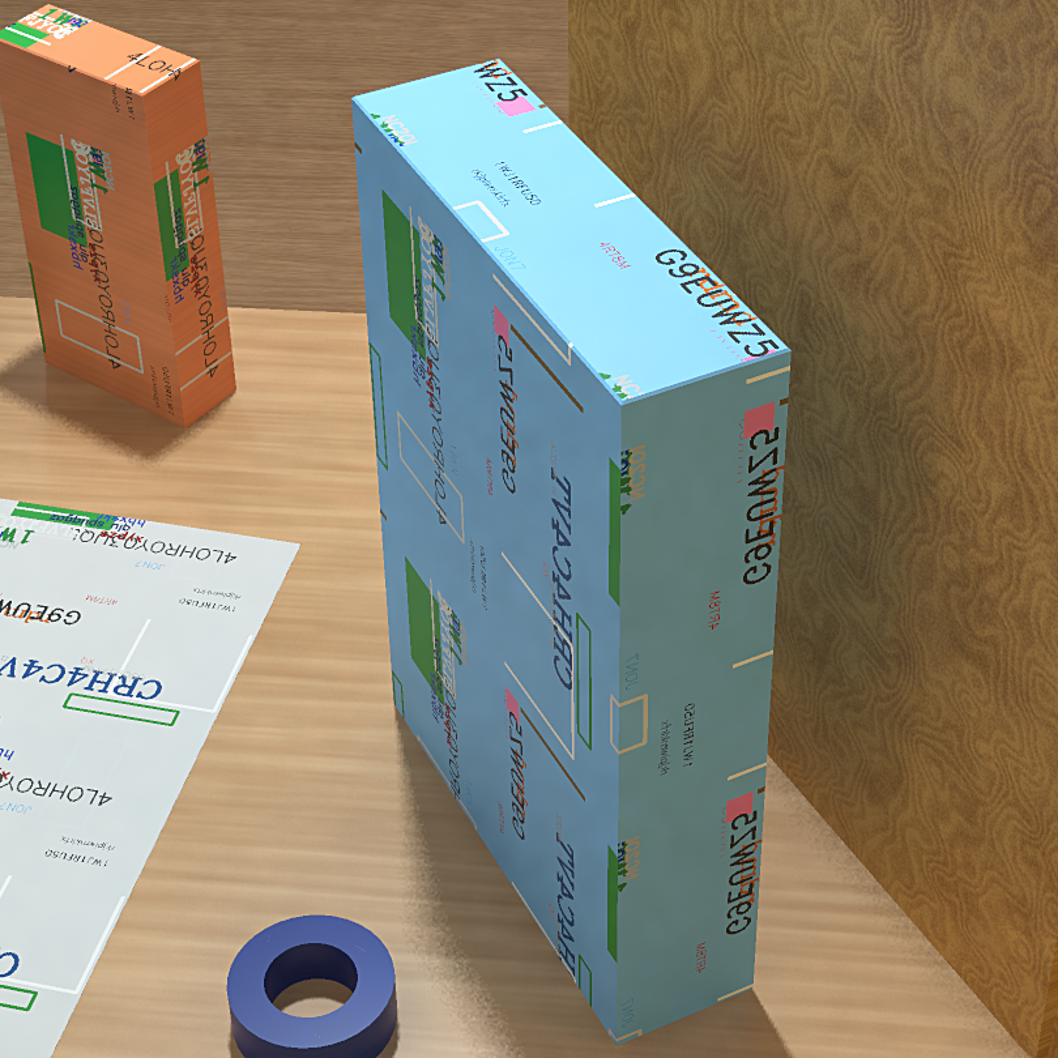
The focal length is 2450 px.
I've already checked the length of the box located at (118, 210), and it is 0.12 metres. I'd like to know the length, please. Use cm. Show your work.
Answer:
Real size = 12.0 cm (your figure)
There's nothing to calculate: the length is 12.0 cm.
